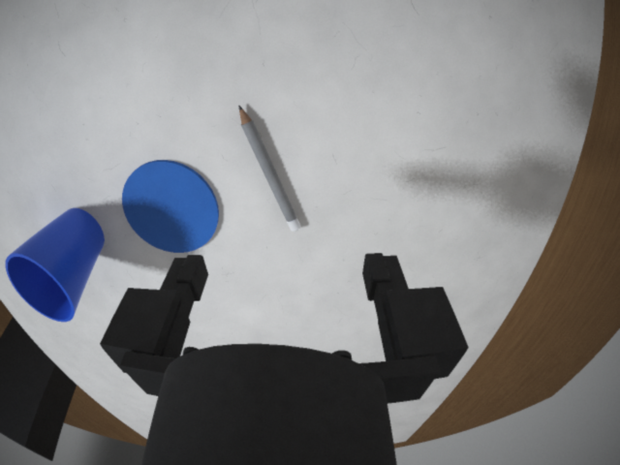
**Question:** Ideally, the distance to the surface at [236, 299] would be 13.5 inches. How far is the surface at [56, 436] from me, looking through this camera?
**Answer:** ~28 inches

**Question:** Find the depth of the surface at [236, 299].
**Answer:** ~11.4 inches

